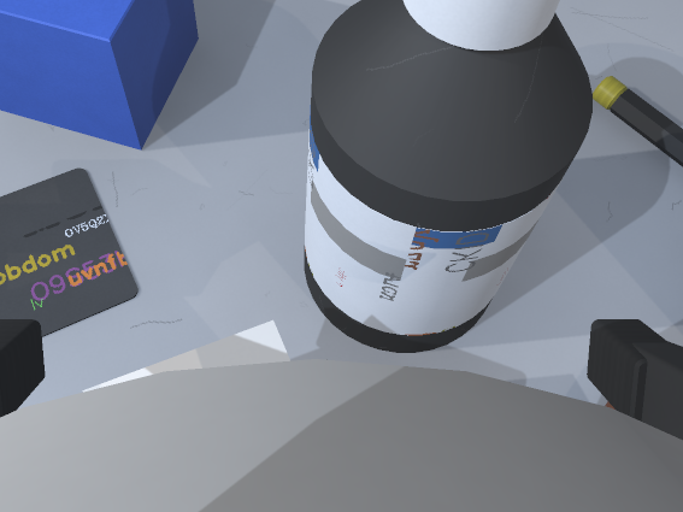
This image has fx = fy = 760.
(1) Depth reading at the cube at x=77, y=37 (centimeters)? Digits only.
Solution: 21.9
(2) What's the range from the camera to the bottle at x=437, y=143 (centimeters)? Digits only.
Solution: 15.2
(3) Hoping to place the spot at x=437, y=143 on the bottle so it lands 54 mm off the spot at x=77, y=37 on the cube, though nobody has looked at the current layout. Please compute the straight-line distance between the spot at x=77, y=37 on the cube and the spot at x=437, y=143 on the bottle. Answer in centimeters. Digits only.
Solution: 12.4
